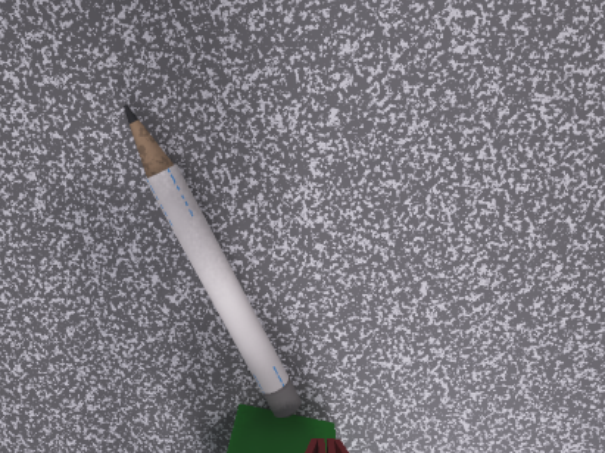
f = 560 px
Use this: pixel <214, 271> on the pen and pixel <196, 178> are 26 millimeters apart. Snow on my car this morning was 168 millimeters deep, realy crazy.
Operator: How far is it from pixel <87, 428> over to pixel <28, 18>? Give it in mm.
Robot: 124 millimeters.
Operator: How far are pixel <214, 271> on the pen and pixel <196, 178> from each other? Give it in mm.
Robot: 26 millimeters.
